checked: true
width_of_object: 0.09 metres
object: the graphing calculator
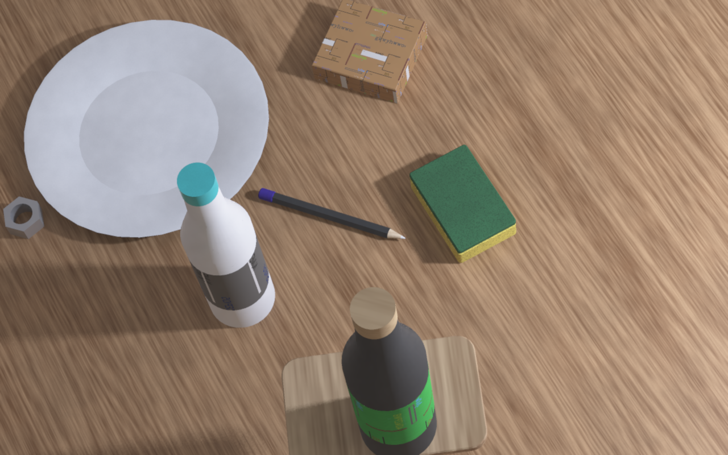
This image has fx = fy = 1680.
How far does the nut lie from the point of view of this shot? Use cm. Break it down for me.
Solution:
Real size ≈ 3.6 cm
Endpoints: (8, 230), (39, 205)
Apparent size = √((39 − 8)² + (230 − 205)²) = 40 px
Depth = focal length × real size / apparent size = 1680 × 3.6 / 40 = 151.2 cm
